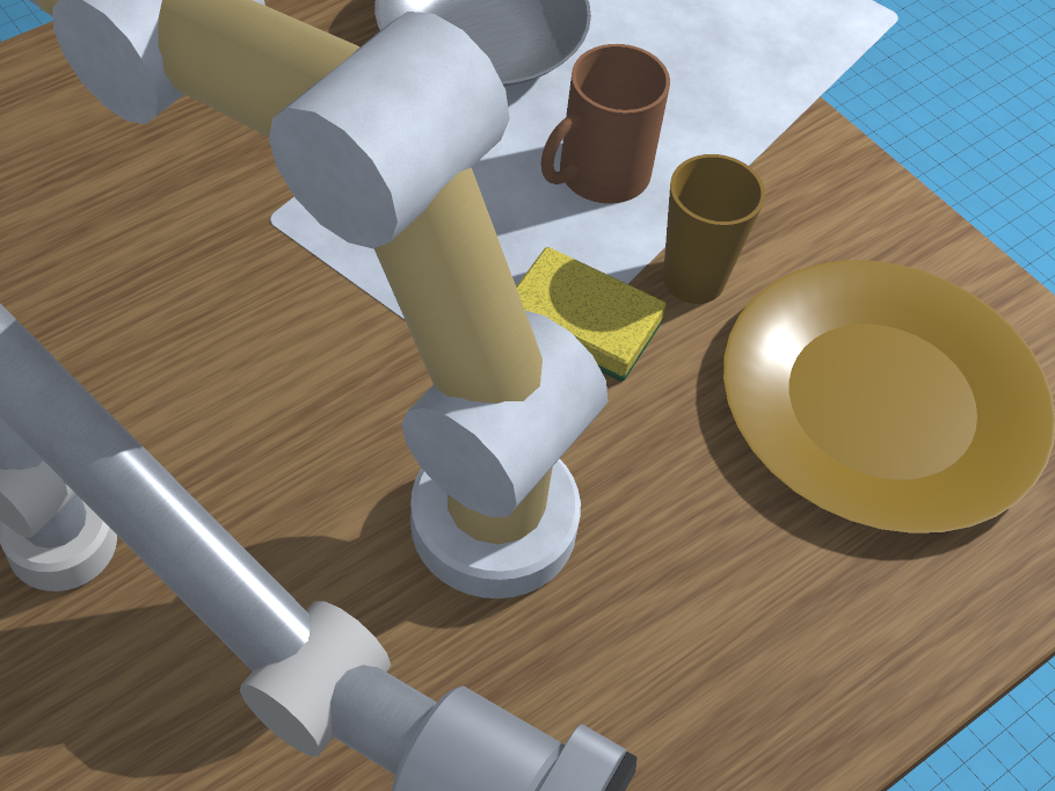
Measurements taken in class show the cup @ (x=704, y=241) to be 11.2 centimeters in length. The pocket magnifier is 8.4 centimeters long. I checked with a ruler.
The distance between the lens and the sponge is 107.2 centimeters.
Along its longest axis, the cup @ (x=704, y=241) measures 11.2 centimeters.
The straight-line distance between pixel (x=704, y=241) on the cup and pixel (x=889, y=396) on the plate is 17.9 centimeters.
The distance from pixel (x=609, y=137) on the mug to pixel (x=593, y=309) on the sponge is 13.7 centimeters.
